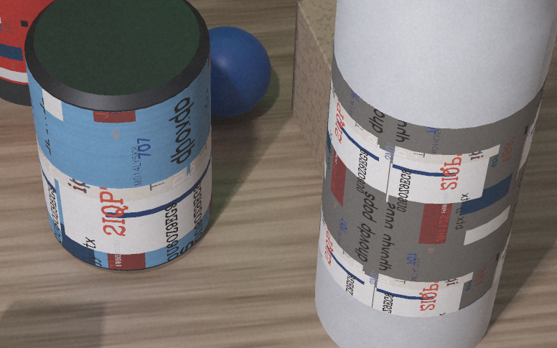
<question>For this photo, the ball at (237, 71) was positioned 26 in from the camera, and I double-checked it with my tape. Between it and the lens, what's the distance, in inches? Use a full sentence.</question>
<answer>Seen from the camera, the ball at (237, 71) lies at a depth of 26 in.</answer>
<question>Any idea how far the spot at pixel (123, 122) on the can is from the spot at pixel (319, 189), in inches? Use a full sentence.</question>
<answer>From the spot at pixel (123, 122) on the can to the spot at pixel (319, 189) it is 5.3 in.</answer>
